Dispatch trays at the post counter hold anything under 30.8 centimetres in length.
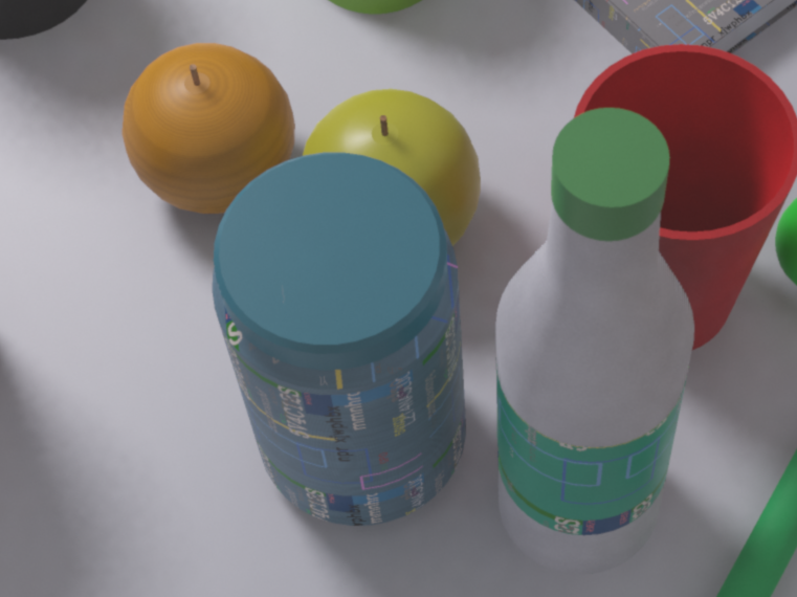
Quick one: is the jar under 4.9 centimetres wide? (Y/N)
N
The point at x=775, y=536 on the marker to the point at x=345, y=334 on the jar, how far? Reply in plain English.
As the crow flies, the point at x=775, y=536 on the marker to the point at x=345, y=334 on the jar is 19.1 centimetres.
